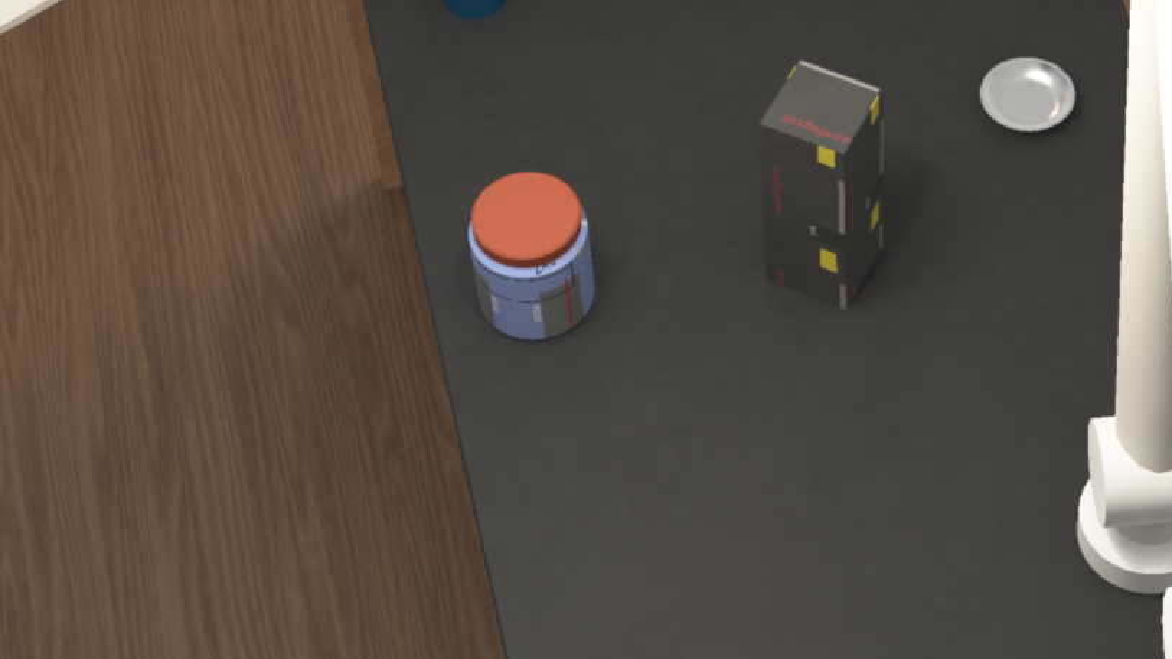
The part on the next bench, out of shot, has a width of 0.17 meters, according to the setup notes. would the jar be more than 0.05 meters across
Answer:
Yes.
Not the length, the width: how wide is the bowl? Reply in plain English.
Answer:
Somewhere near 0.08 meters.
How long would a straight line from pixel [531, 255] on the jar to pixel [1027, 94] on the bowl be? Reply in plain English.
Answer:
That's roughly 0.46 meters.
